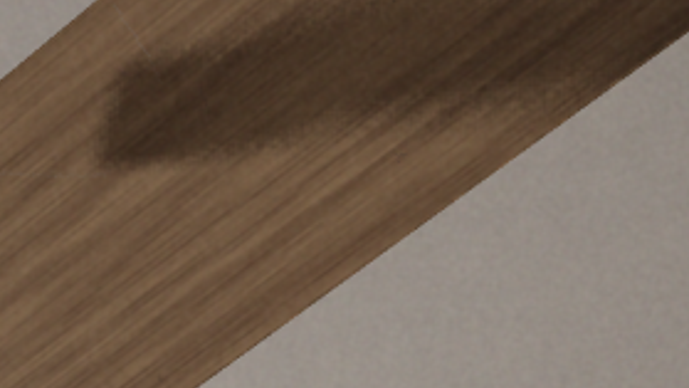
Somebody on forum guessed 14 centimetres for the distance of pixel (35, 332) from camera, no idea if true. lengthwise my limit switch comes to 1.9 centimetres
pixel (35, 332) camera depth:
11.3 centimetres
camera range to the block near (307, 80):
10.7 centimetres
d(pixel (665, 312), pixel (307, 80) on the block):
9.7 centimetres
